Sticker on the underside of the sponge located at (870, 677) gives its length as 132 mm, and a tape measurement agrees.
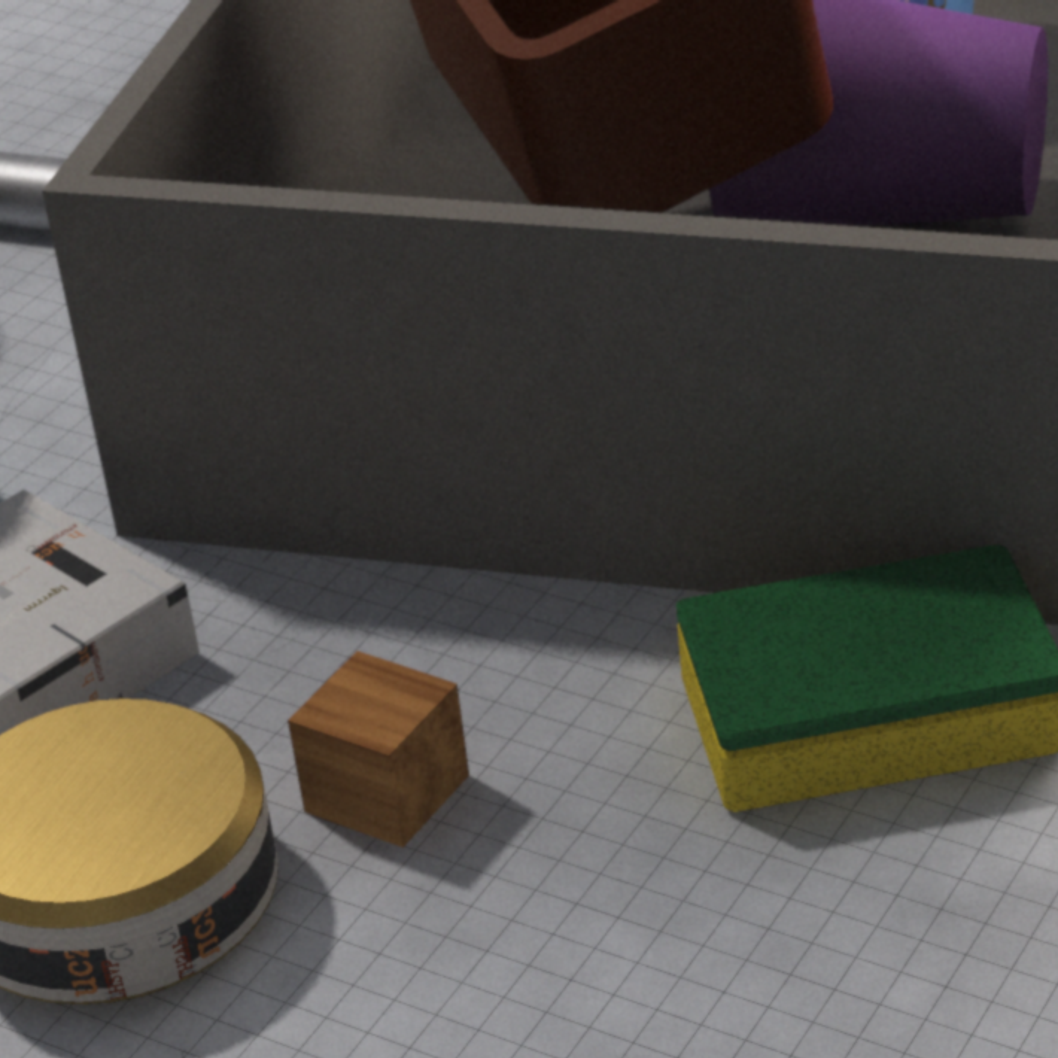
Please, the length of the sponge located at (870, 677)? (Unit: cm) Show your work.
Physical span ≈ 13.2 cm (given)
So the length is 13.2 cm.
